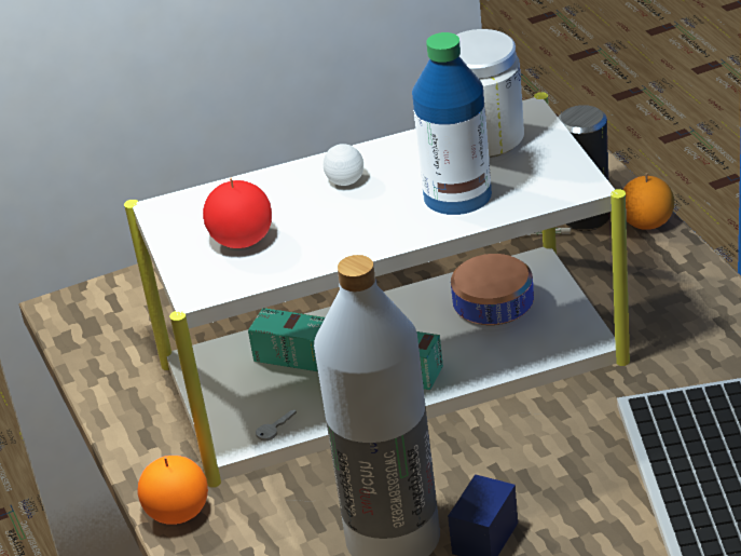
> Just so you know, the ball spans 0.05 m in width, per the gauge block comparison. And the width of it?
Measured across, the ball comes to 0.05 m.
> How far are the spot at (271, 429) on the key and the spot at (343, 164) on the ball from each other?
The direct distance between the spot at (271, 429) on the key and the spot at (343, 164) on the ball works out to 0.35 m.
